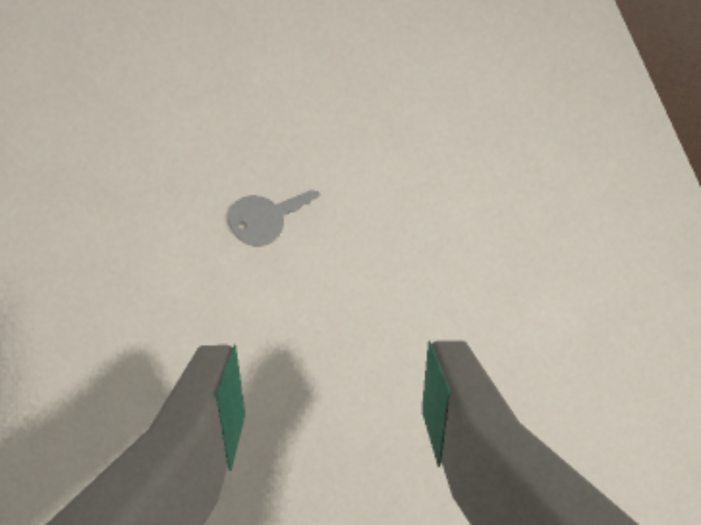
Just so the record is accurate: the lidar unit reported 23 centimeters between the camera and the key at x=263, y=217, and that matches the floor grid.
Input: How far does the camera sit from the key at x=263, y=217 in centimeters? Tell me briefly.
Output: The camera is 23cm from the key at x=263, y=217.
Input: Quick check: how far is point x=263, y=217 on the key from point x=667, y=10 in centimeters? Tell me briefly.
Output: Straight line: 290cm.
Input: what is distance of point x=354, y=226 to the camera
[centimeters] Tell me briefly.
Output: 25.2cm from the camera.
